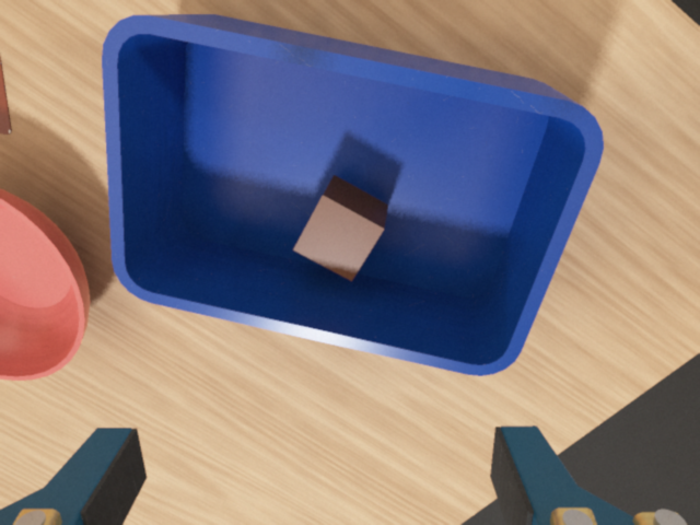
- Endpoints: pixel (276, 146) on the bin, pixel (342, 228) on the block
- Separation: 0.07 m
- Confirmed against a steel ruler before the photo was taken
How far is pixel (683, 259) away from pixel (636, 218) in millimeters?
42 mm
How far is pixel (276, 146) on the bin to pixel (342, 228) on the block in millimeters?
70 mm
